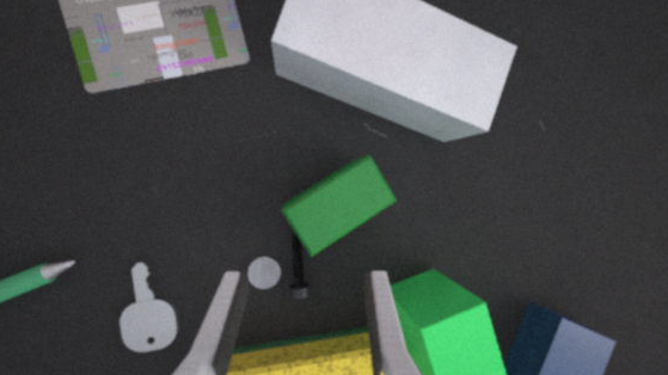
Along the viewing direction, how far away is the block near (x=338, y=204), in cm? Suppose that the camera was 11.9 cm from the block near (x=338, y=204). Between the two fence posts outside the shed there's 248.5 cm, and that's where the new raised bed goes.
I'll go with the given 11.9 centimetres.
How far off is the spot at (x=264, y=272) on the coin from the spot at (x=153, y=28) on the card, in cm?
Straight line: 12.1 centimetres.
